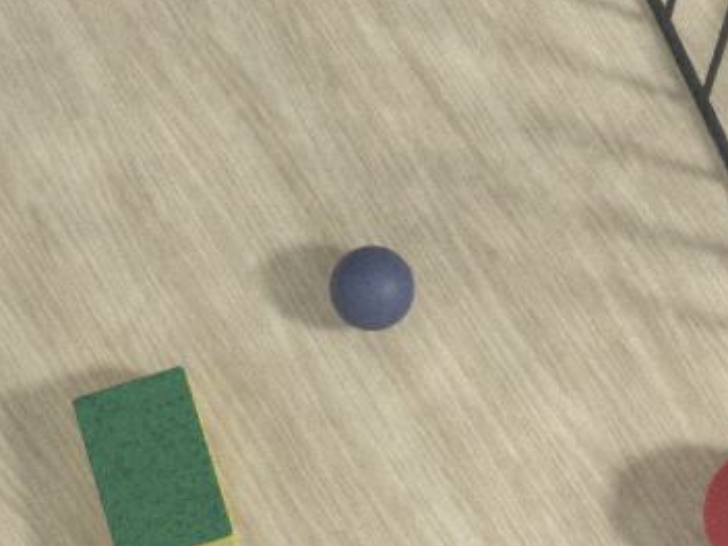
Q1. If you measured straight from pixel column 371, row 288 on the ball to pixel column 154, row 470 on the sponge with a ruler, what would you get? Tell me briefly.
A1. Close to 0.14 metres.

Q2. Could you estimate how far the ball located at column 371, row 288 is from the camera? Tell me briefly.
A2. 1.28 metres from the camera.

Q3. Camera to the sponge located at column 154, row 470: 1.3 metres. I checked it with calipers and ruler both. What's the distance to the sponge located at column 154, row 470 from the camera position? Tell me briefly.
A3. It's 1.3 metres away.

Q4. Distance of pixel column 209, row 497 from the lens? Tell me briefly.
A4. The camera is 1.3 metres from pixel column 209, row 497.

